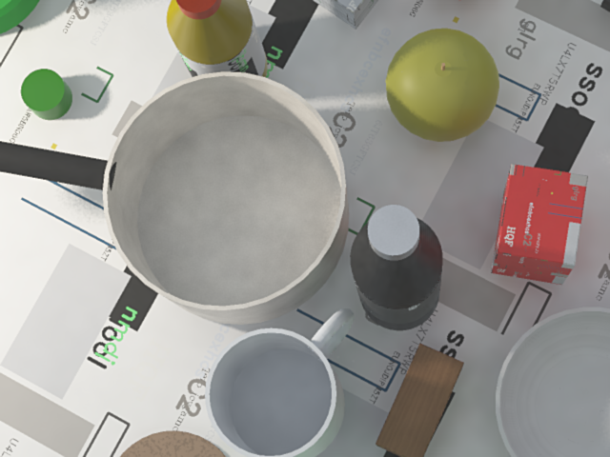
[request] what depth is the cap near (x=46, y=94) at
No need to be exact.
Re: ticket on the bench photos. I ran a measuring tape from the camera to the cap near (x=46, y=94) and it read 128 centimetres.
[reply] 128 centimetres
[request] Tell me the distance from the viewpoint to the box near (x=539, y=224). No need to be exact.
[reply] 114 centimetres
